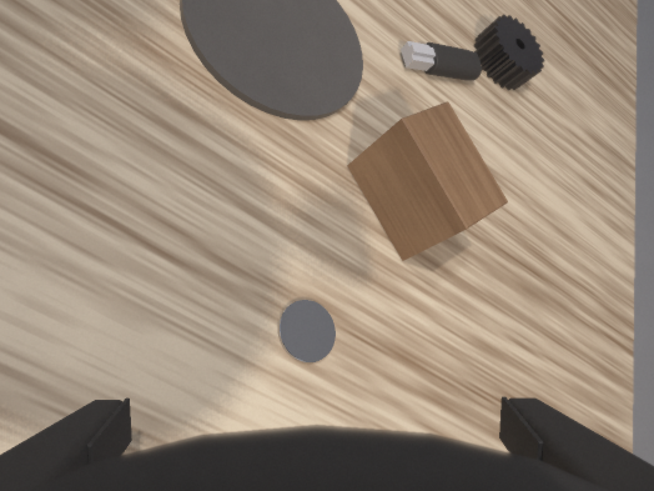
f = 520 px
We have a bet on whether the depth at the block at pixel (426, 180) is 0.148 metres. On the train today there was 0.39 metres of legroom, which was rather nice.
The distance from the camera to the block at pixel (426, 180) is 0.202 metres.
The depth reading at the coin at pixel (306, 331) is 0.192 metres.
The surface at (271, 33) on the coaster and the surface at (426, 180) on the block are 0.098 metres apart.
